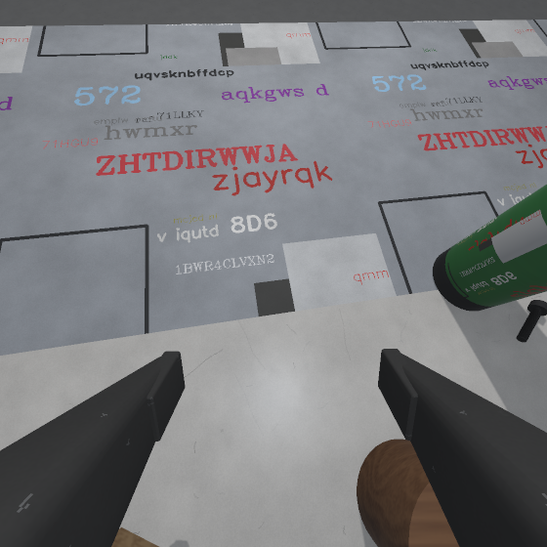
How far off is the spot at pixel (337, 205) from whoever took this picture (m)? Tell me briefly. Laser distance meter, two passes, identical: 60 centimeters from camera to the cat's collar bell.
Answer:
Close to 0.228m.
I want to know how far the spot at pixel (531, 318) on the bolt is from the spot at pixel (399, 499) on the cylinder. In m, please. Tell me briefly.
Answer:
About 0.164m, straight-line.
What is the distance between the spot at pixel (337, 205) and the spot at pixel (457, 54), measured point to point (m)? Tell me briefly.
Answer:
About 0.267m, straight-line.
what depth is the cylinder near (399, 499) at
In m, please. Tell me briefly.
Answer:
About 0.118m.
